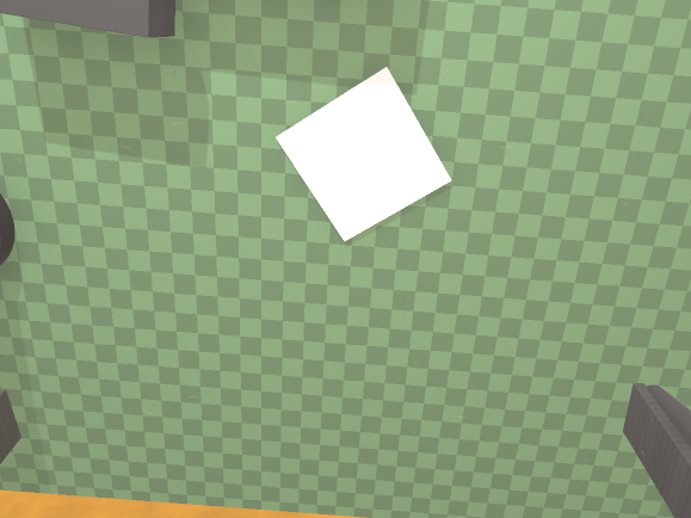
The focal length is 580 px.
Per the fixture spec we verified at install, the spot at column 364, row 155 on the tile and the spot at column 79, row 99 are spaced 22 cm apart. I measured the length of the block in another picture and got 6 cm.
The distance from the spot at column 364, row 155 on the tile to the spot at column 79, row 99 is 22 cm.
